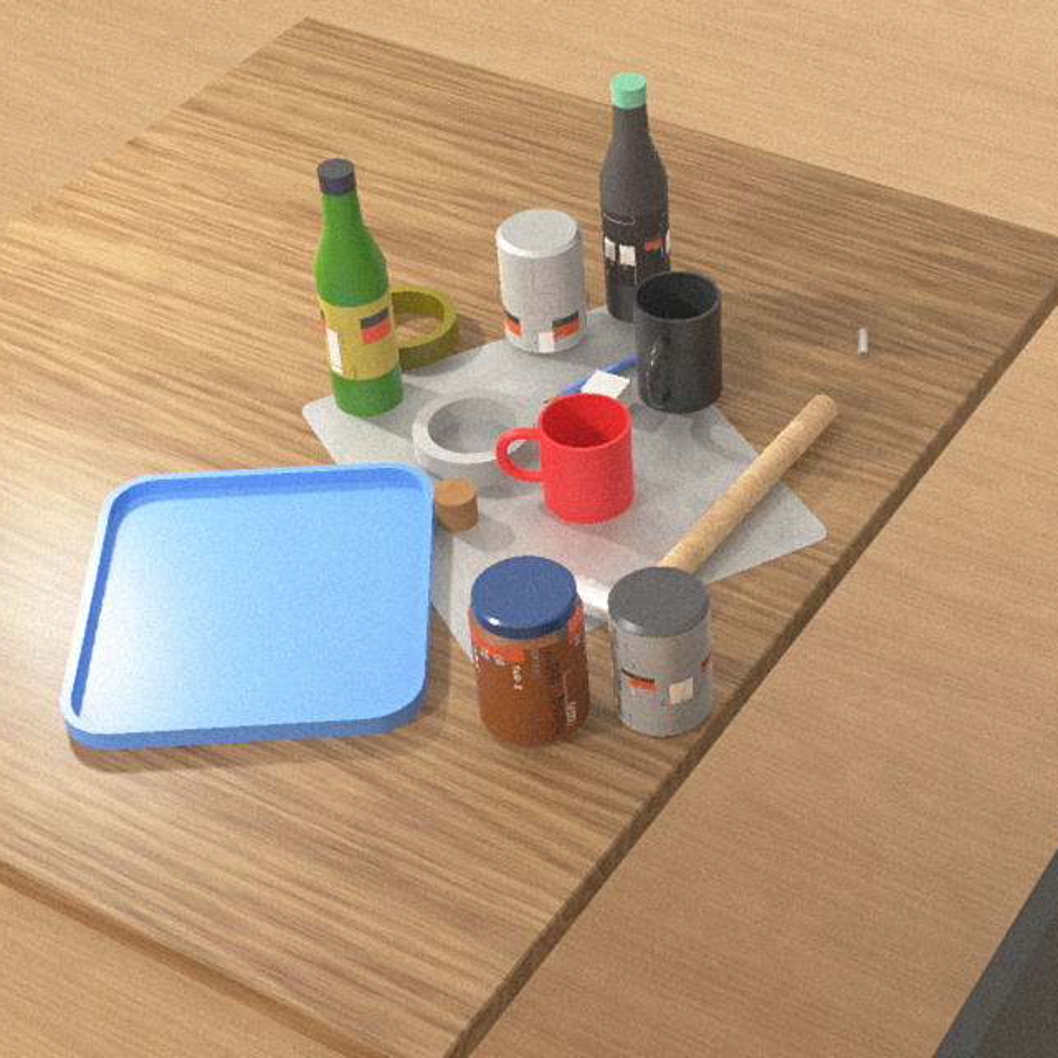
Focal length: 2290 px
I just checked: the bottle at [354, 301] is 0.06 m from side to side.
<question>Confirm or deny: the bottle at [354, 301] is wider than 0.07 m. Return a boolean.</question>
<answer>false</answer>
